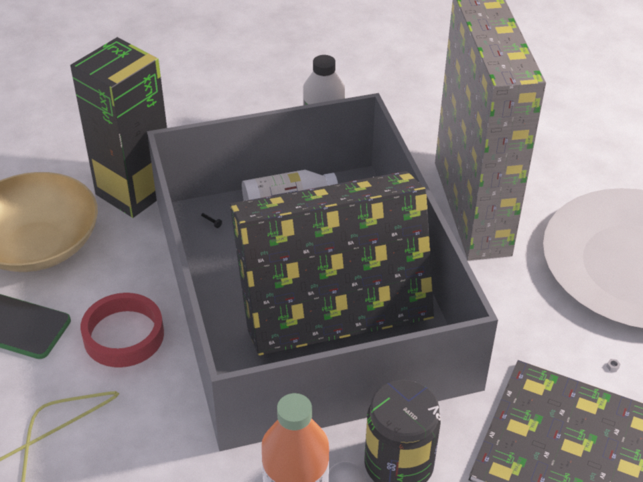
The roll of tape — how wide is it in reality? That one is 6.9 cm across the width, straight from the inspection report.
6.9 cm
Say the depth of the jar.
75.6 cm
